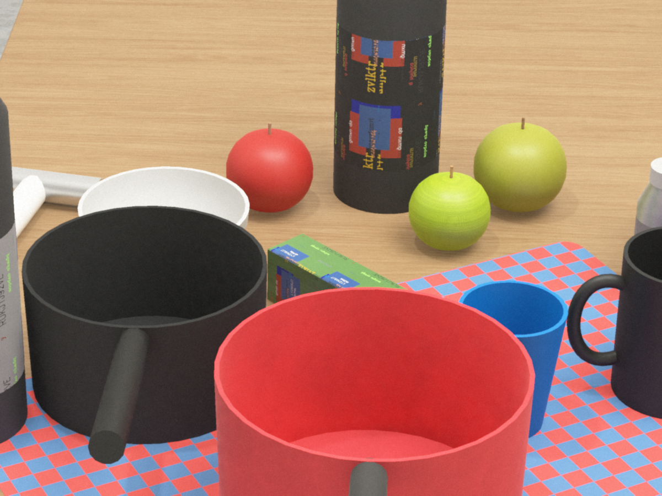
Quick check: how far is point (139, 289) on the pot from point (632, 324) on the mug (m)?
0.37 metres
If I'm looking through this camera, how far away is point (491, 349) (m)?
1.37 metres
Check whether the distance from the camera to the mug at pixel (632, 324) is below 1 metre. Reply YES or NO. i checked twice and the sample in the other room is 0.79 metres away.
NO
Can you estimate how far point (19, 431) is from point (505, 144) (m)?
0.48 metres
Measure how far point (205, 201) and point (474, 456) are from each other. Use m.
0.49 metres
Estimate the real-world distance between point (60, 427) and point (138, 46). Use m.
0.64 metres
